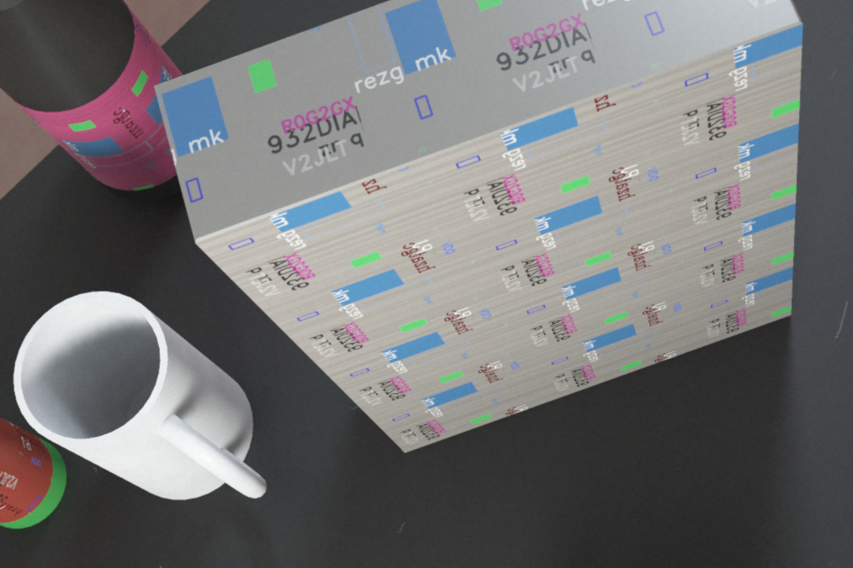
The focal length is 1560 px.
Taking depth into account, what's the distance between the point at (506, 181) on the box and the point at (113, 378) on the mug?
30 cm.
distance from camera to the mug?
71 cm.
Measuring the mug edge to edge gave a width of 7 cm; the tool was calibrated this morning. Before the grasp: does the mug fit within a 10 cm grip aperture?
Yep.
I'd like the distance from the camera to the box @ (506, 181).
53 cm.
